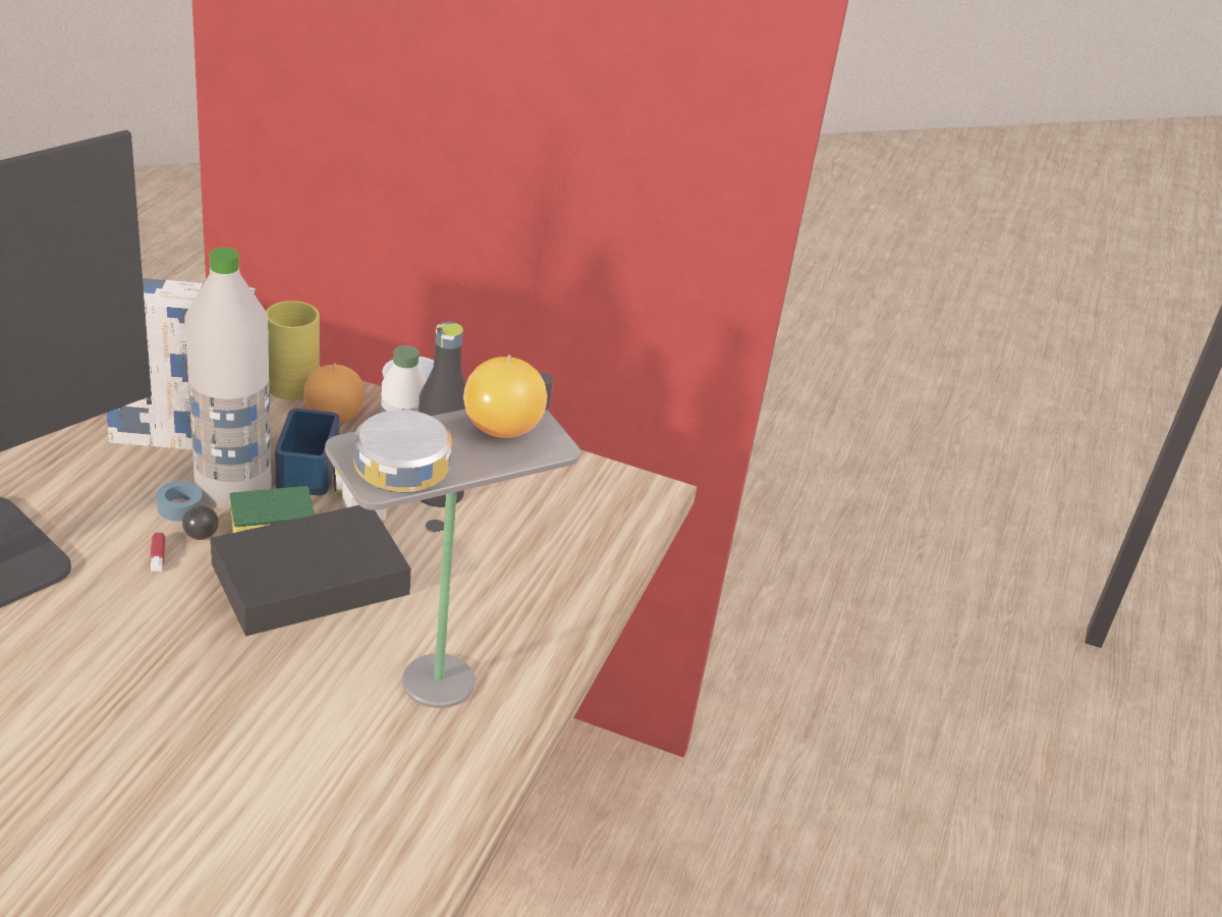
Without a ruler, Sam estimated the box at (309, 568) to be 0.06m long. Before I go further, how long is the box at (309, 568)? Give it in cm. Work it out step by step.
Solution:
Depth: about 159.9 cm
Opposite edges: (223, 588), (395, 544)
Apparent size = sqrt((395 - 223)^2 + (588 - 544)^2) = 178 px
Focal length: about 1470 px
Actual size = depth * apparent size / focal length = 159.9 * 178 / 1470 = 19.4 cm
